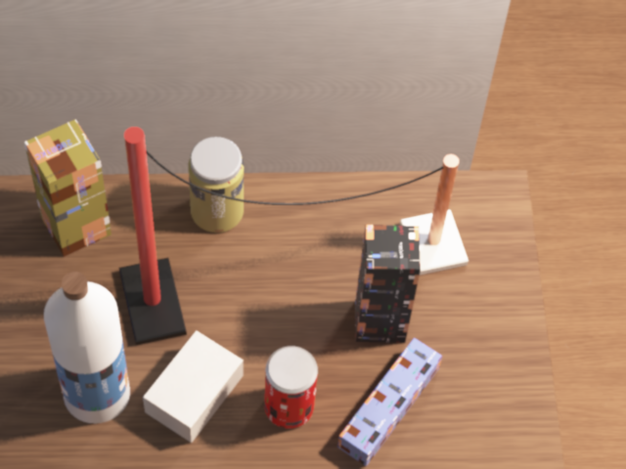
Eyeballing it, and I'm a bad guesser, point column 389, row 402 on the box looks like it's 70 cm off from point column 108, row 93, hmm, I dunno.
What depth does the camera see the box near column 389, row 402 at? About 201 cm.
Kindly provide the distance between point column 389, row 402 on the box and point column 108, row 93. About 88 cm.
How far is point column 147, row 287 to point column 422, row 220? About 41 cm.
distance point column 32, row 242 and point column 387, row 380 About 54 cm.
